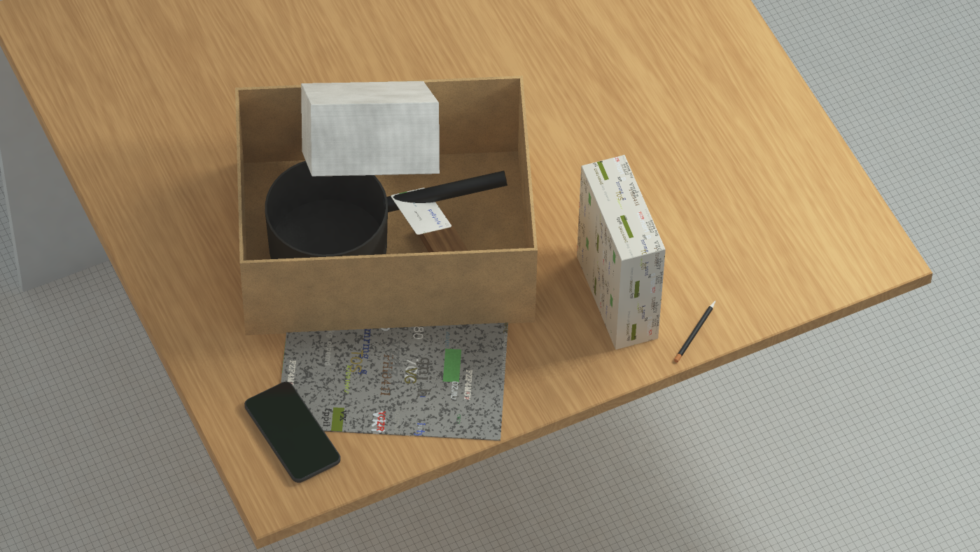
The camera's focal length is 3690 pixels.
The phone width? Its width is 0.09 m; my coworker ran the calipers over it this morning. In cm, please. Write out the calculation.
True size: about 9.0 cm, as given
So the width is 9.0 cm.
